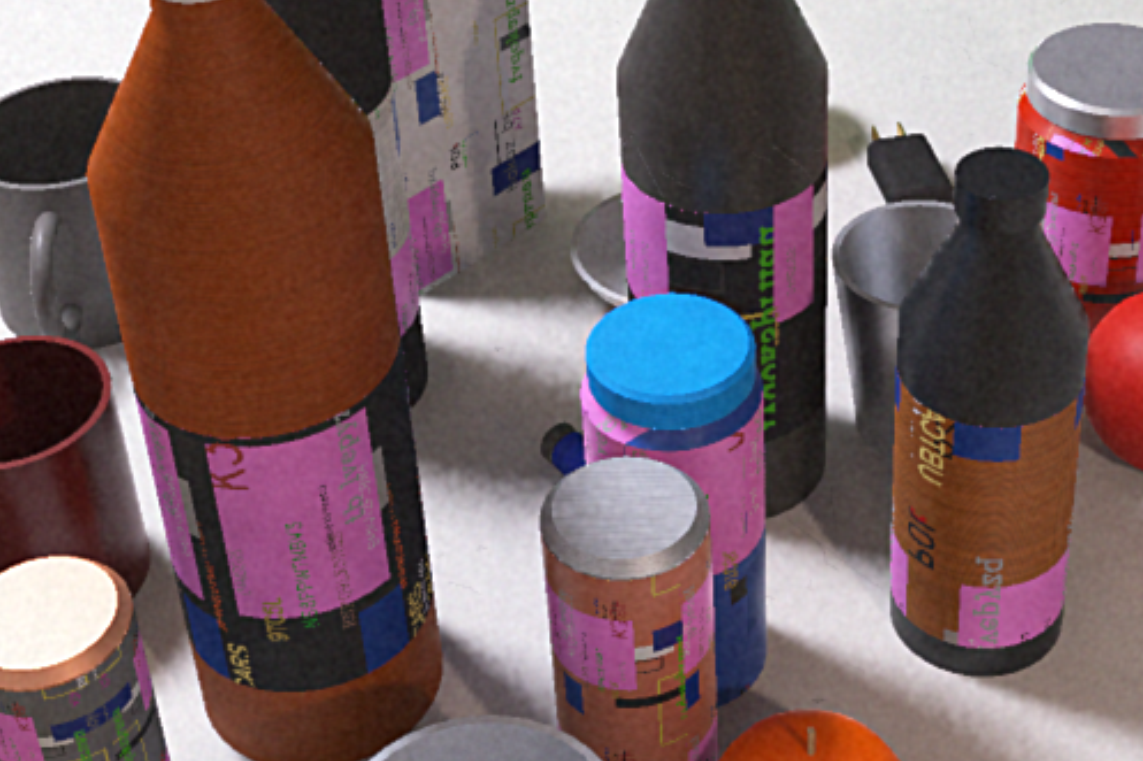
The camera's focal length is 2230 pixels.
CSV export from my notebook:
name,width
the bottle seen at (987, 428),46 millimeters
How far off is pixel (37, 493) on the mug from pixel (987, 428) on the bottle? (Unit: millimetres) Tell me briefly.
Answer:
Straight-line distance, pixel (987, 428) on the bottle to pixel (37, 493) on the mug: 255 millimeters.
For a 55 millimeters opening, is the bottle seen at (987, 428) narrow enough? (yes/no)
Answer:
yes
